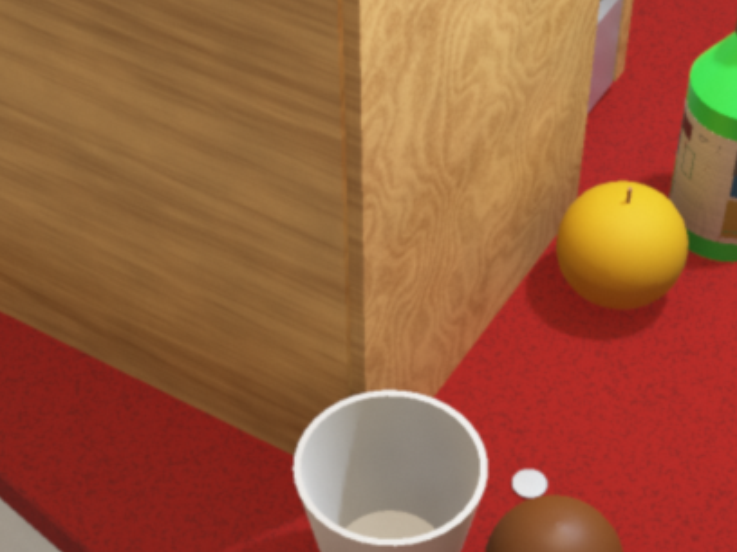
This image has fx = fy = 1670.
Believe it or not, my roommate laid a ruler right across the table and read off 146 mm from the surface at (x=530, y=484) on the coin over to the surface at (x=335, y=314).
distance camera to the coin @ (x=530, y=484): 791 mm
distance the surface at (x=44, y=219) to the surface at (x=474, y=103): 216 mm
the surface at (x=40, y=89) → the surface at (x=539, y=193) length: 268 mm
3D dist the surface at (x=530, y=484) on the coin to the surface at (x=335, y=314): 146 mm
